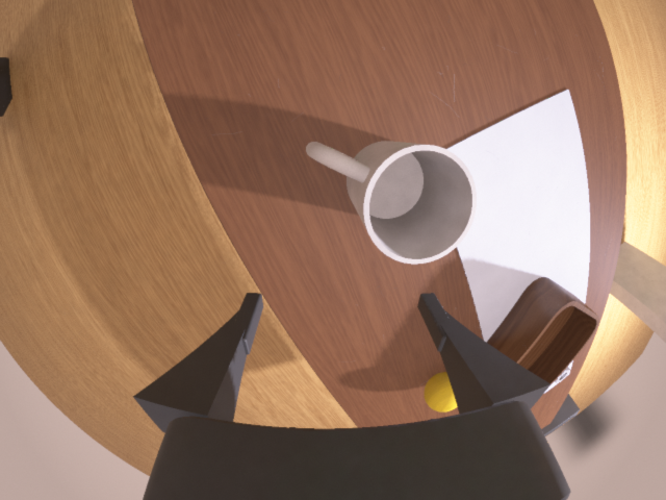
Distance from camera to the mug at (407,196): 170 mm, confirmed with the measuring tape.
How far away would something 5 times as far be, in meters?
It works out to 0.85 m.

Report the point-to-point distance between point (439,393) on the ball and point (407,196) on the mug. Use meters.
Straight line: 0.196 m.

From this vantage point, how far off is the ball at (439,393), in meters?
That's 0.223 m.

